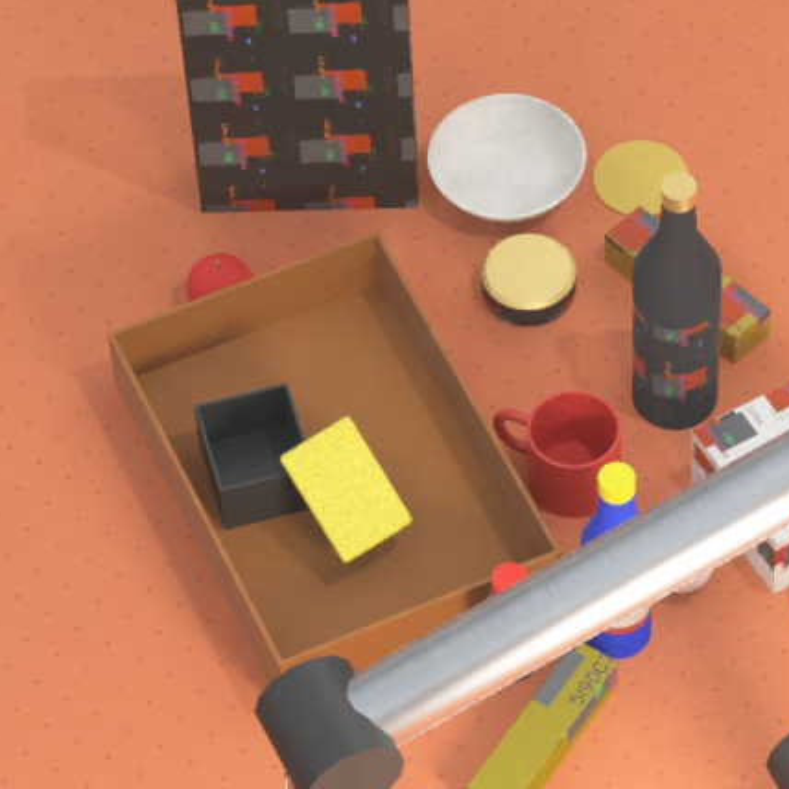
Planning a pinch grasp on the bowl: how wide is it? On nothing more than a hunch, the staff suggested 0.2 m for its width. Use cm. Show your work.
Depth: about 407.8 cm
Edge pixels: (428, 157), (585, 157)
Span in the image = 585 - 428 = 157 px
Focal length: about 4470 px
Physical span = depth * span in the image / focal length = 407.8 * 157 / 4470 = 14.3 cm
